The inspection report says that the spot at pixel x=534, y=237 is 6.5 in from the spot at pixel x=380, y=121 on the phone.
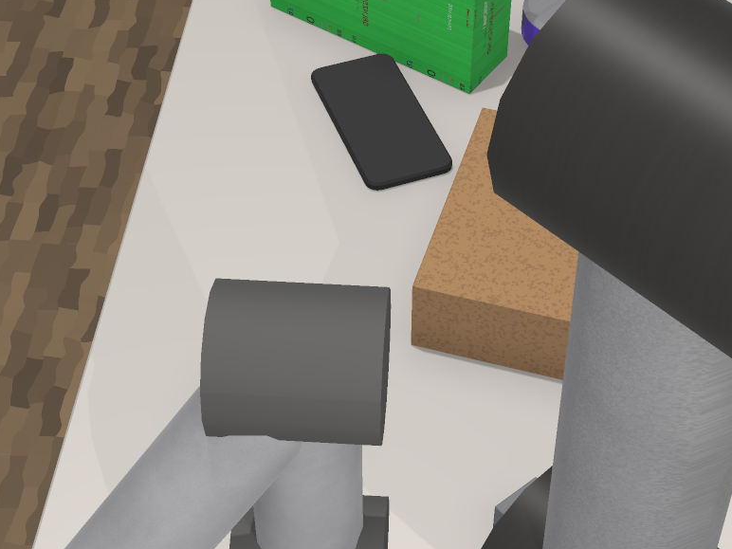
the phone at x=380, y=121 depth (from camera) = 37.5 in.
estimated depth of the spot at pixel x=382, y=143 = 37 in.
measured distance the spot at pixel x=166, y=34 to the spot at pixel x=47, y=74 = 5.7 in.
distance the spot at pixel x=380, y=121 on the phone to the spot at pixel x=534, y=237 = 6.5 in.
